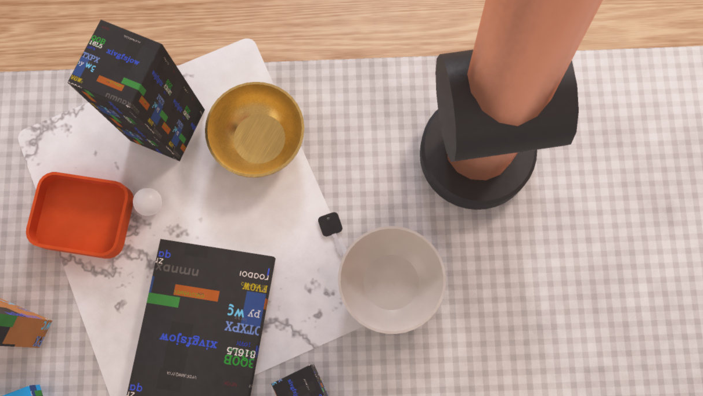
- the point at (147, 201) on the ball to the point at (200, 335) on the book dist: 17 cm
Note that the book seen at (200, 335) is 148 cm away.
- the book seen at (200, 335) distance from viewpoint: 148 cm
